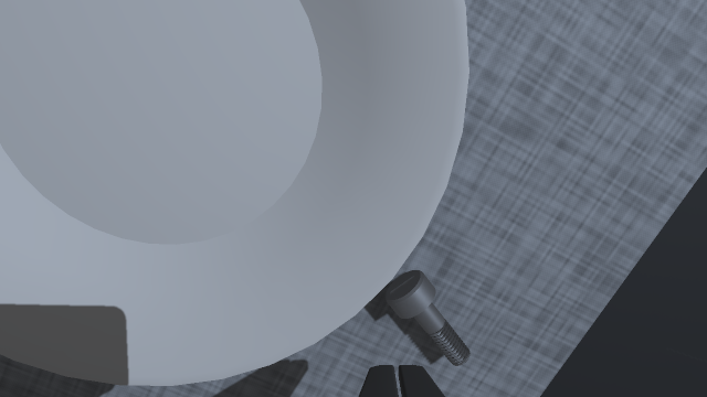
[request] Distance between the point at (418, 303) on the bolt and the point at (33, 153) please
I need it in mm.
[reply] 124mm
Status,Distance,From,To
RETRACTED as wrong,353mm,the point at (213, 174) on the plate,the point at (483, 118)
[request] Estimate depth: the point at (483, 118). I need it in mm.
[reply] 134mm
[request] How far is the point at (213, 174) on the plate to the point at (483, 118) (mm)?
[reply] 86mm
